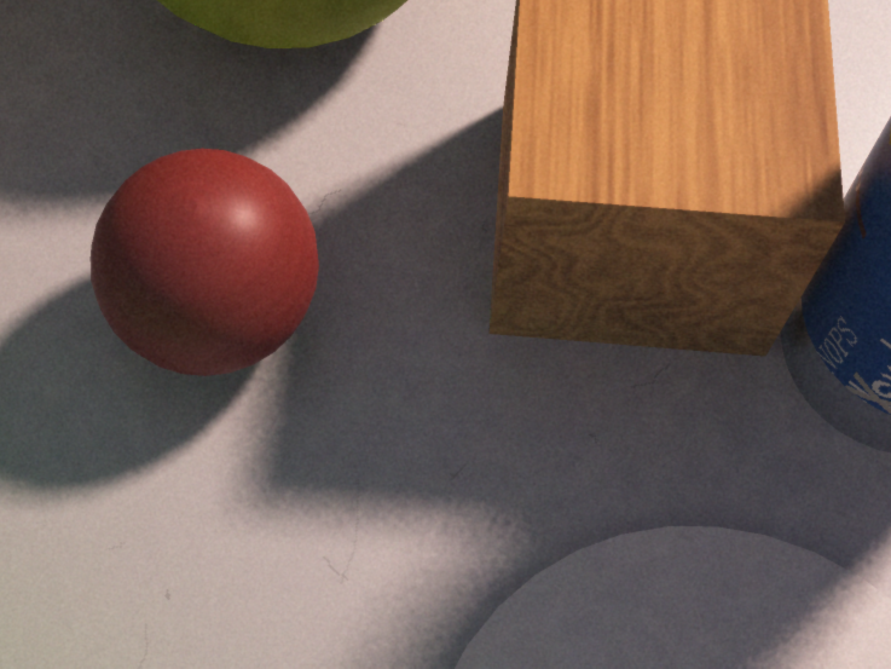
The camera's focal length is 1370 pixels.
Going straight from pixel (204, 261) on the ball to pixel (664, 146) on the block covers 8 centimeters.
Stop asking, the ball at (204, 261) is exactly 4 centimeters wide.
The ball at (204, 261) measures 4 centimeters across.
